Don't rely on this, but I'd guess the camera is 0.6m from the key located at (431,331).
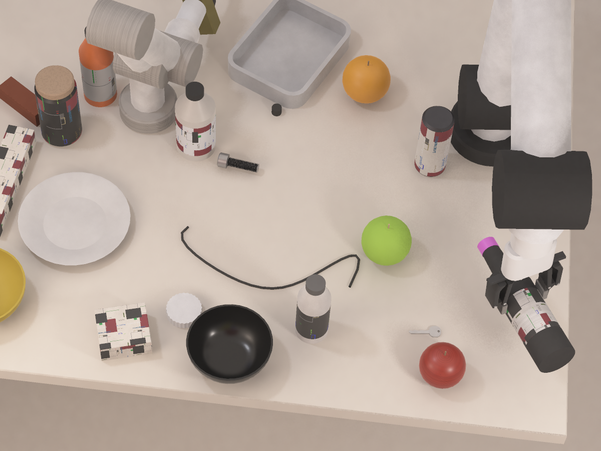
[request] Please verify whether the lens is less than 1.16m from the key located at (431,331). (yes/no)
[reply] No
